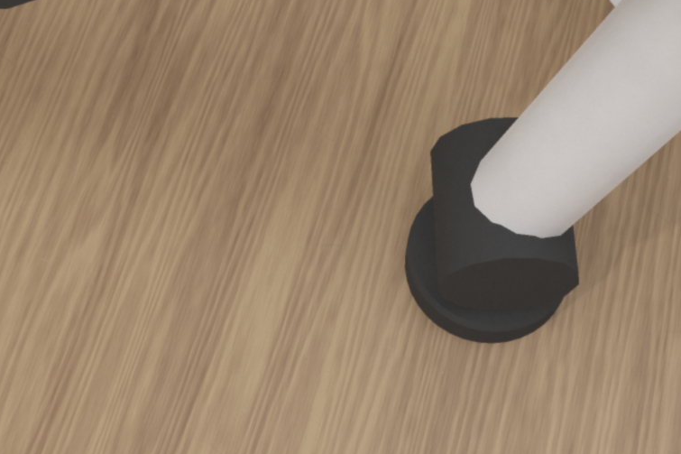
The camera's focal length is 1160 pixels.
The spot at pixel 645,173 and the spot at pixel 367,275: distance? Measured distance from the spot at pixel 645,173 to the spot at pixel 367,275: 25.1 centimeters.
25.1 centimeters

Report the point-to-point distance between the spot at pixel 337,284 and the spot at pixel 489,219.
17.5 centimeters

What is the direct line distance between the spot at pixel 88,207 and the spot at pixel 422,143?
28.1 centimeters

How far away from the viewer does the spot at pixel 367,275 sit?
92.6 centimeters

